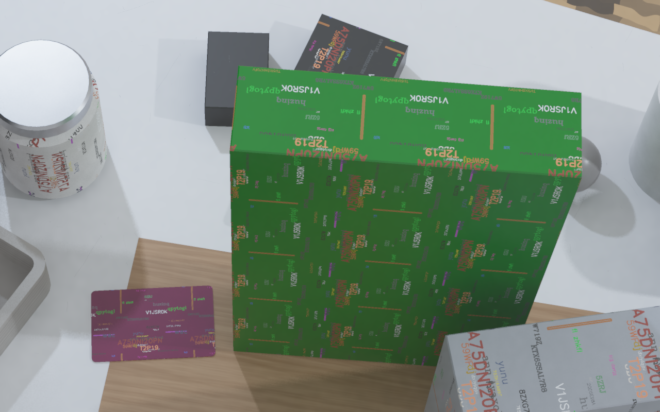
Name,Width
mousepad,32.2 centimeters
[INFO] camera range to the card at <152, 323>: 118.5 centimeters.
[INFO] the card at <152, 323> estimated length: 8.5 centimeters.
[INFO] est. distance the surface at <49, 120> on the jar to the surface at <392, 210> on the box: 28.8 centimeters.
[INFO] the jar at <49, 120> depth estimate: 113.6 centimeters.
